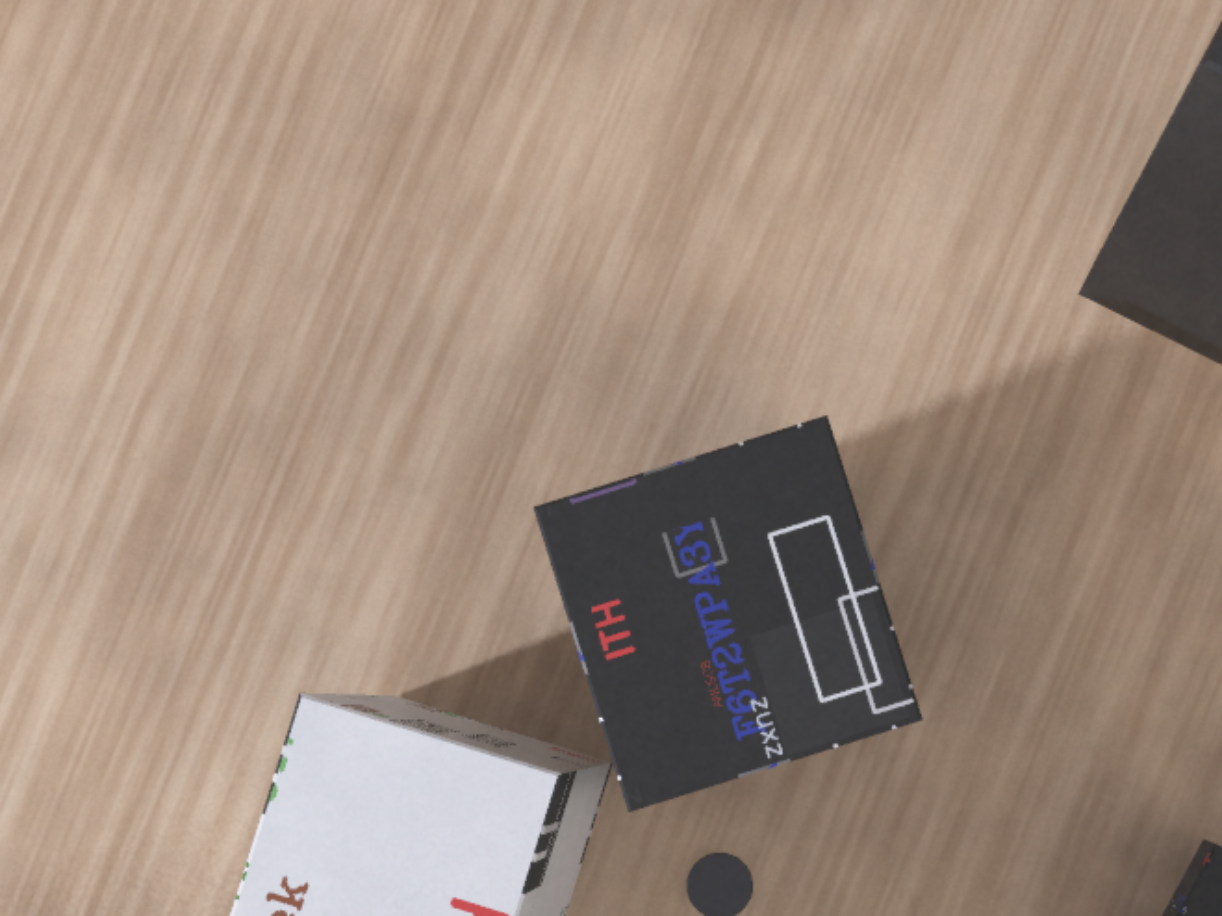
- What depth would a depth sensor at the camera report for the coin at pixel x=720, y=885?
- 1149mm, roughly.
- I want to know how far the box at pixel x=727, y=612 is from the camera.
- Approximately 954mm.
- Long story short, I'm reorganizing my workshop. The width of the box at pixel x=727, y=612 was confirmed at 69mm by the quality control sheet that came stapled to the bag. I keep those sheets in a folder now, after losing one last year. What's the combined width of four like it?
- That comes to 276mm.
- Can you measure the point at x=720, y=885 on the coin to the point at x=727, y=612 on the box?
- Straight line: 209mm.
